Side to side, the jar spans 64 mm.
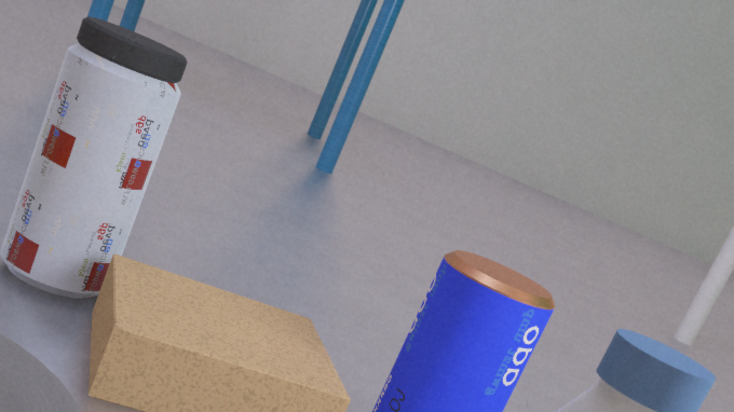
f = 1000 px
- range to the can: 526 mm
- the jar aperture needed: 64 mm
